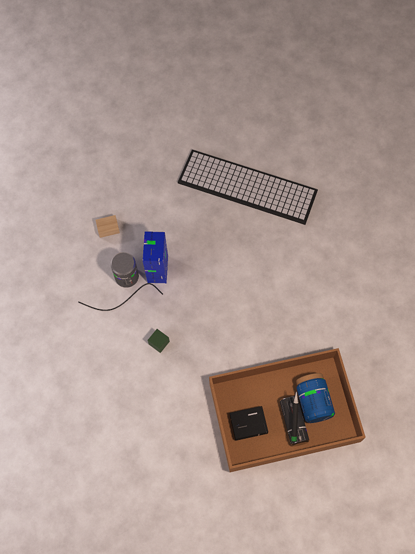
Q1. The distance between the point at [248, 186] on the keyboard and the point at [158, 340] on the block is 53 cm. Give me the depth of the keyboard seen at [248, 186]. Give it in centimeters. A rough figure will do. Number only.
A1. 214

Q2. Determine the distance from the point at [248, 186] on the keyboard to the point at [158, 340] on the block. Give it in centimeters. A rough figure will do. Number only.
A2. 53

